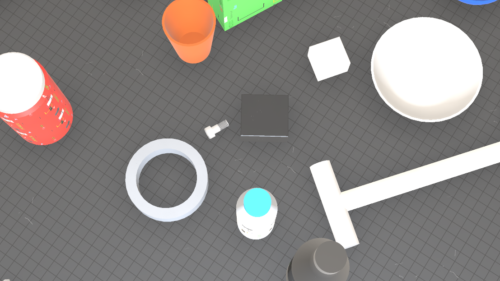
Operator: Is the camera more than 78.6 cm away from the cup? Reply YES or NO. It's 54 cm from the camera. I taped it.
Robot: NO
